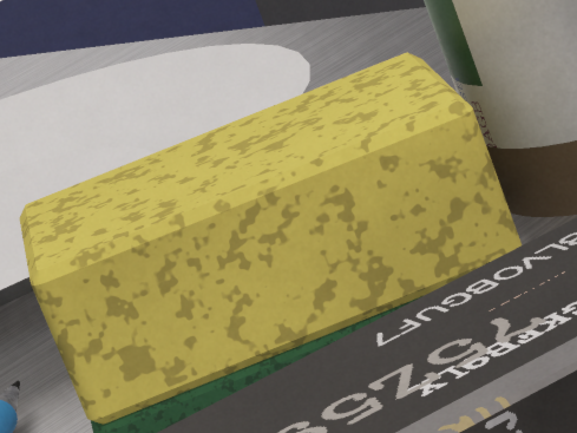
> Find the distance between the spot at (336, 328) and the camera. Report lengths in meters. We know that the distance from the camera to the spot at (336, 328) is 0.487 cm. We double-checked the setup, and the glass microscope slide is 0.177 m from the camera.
Roughly 0.487 m. The 0.487 cm figure must have the wrong number or unit.
